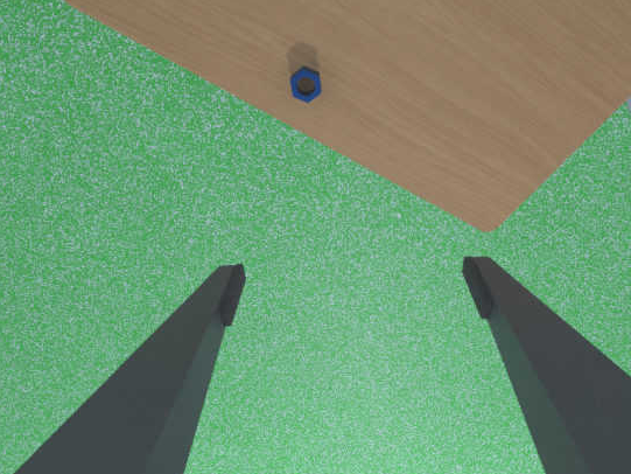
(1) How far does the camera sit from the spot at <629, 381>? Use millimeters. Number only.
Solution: 77
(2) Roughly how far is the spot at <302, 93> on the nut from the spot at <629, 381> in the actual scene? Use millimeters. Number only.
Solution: 239
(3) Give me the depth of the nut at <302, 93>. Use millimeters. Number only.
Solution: 269
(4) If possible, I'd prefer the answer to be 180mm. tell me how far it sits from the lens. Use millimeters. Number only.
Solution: 269
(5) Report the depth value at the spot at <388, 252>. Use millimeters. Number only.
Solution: 361
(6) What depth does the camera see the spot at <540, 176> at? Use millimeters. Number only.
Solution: 310
